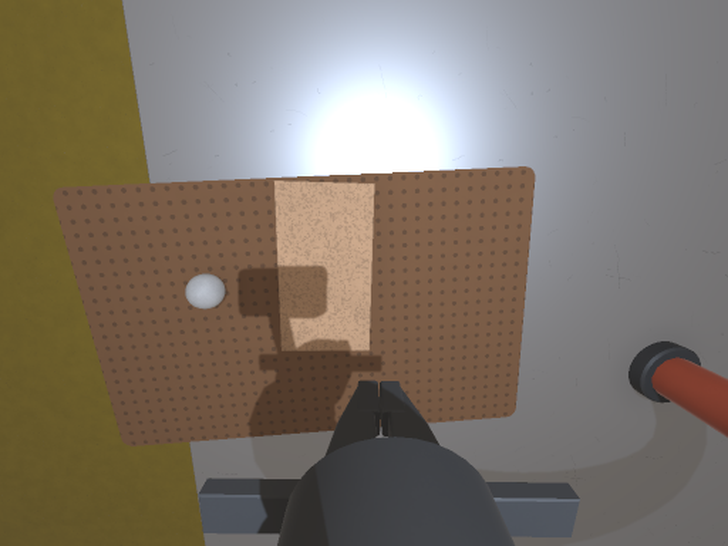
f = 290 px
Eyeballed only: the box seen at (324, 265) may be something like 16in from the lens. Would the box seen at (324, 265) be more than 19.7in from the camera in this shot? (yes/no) No.
